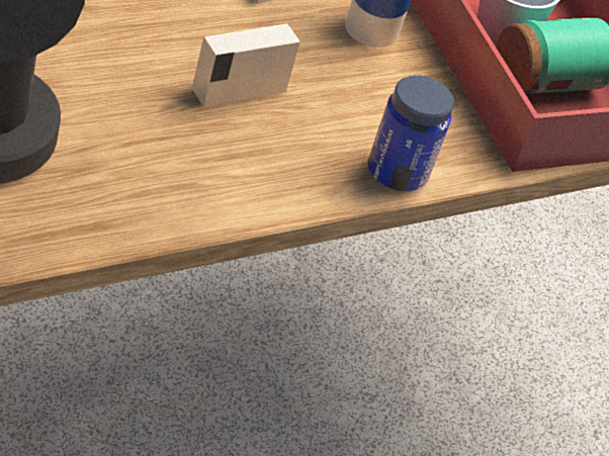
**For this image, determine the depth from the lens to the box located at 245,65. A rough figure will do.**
~1.5 meters

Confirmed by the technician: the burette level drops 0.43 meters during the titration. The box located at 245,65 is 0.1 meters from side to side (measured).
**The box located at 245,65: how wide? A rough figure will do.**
0.1 meters

